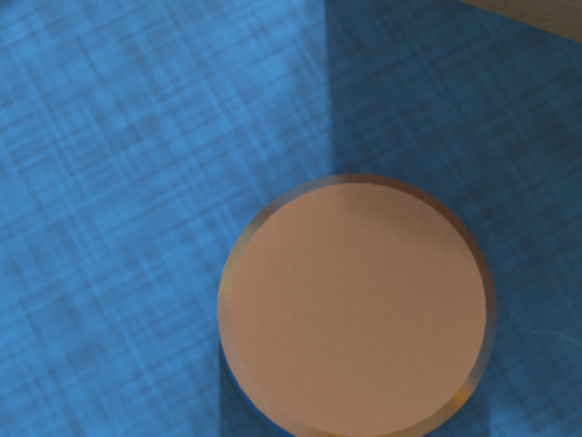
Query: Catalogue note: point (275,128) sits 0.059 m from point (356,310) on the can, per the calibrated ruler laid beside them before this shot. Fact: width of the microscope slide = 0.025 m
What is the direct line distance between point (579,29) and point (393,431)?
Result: Around 0.114 m
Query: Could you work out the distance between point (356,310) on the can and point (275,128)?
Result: 0.059 m
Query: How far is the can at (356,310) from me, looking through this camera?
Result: Around 0.319 m
